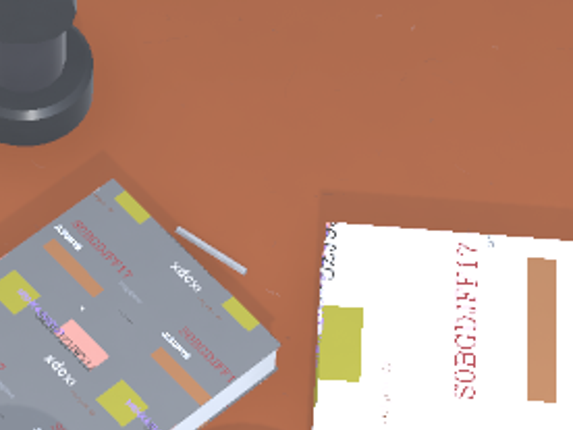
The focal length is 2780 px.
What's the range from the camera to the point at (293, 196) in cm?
Approx. 163 centimeters.
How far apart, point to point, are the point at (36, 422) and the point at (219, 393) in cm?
Approx. 10 centimeters.
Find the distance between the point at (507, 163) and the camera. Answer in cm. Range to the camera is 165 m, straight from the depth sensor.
165 m can't be right. It looks like about 165 centimeters.
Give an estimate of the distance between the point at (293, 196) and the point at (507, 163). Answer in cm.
Approx. 13 centimeters.
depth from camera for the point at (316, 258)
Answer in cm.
Approx. 160 centimeters.
